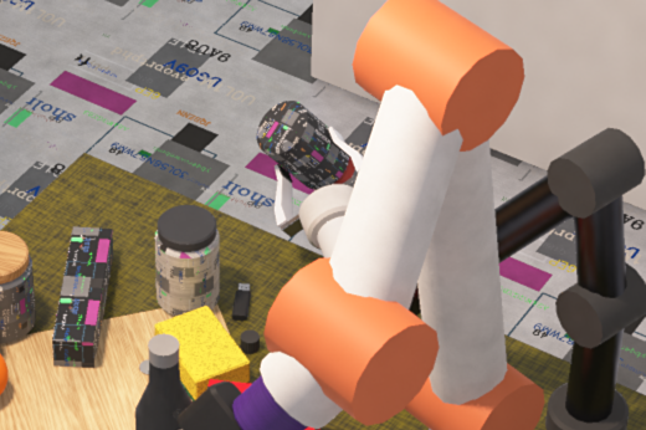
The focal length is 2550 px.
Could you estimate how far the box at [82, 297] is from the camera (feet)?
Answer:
I'd say 9.1 feet.
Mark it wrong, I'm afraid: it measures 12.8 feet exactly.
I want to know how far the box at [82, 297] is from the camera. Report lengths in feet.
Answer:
Depth: 12.8 feet.
